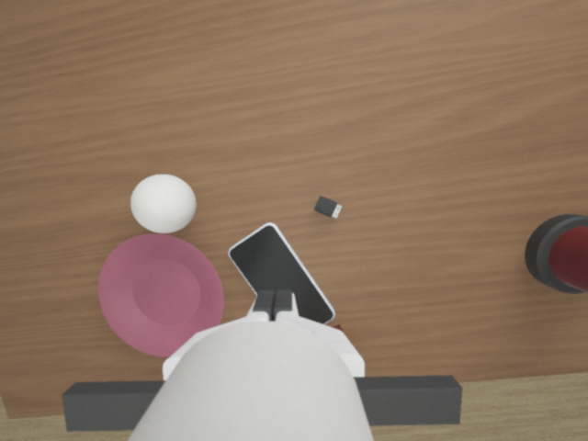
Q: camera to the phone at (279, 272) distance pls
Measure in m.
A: Approximately 0.334 m
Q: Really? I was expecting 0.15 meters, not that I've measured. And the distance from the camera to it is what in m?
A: Approximately 0.334 m
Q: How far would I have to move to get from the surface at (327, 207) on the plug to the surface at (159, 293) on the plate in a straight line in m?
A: Approximately 0.248 m
